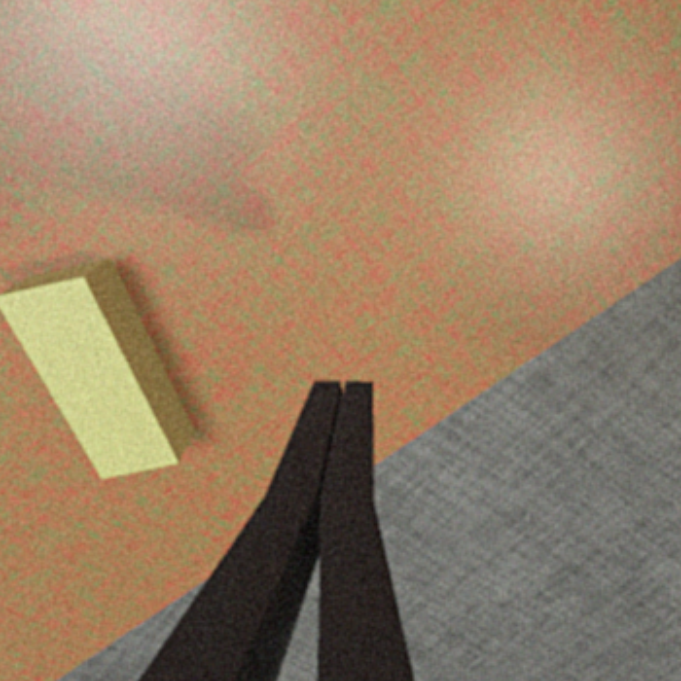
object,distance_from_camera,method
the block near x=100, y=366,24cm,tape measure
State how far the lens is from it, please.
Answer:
24cm
